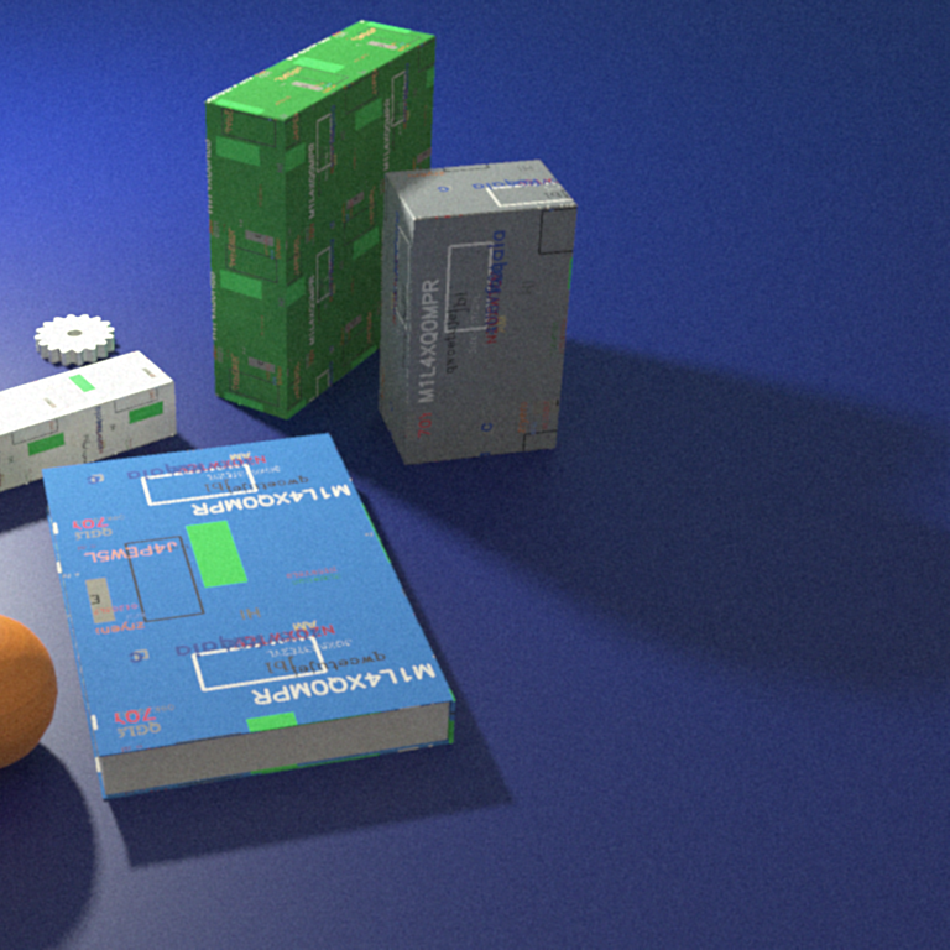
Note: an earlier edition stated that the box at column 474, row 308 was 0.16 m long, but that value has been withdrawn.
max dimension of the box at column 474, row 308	0.171 m
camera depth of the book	0.858 m
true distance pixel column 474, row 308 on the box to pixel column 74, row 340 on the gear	0.293 m
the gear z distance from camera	1.133 m
